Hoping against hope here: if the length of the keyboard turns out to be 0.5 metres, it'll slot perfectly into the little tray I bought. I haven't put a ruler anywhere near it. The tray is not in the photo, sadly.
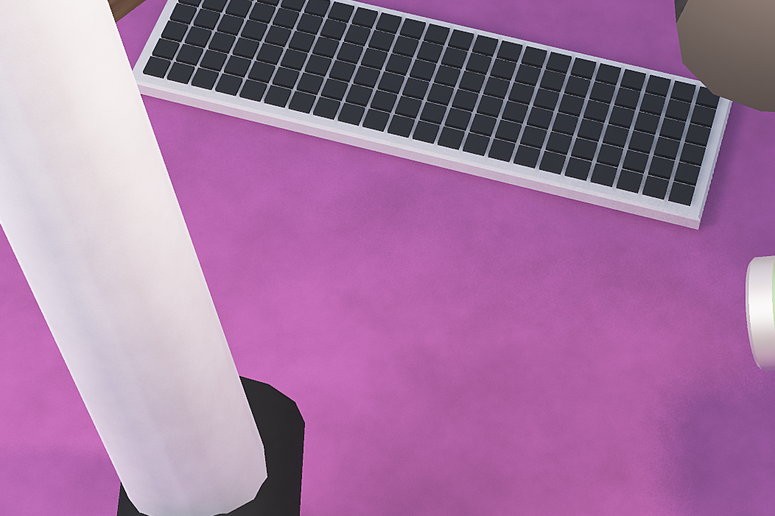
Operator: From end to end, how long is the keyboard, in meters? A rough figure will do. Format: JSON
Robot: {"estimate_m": 0.4}
